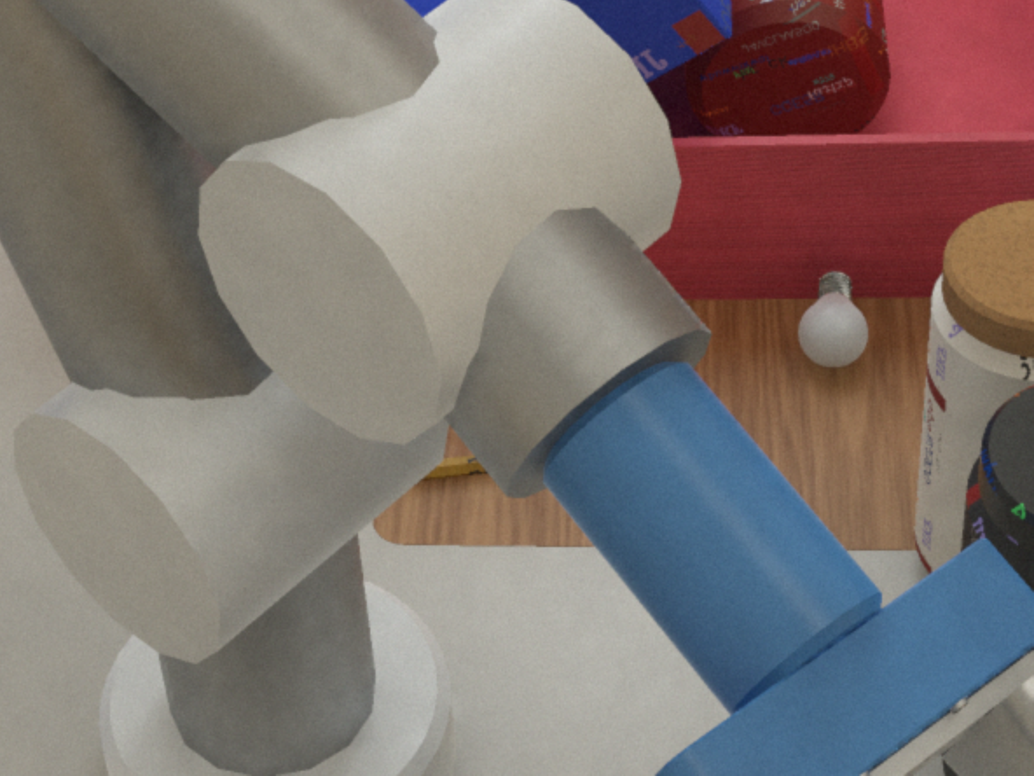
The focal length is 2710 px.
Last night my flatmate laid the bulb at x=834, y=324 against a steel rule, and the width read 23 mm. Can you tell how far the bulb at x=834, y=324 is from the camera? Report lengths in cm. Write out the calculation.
Physical span ≈ 2.3 cm (from the question)
Endpoints: (808, 308), (867, 336)
Span in pixels = √((867 - 808)² + (336 - 308)²) = 65 px
Depth = focal length × physical span / span in pixels = 2710 × 2.3 / 65 = 95.9 cm
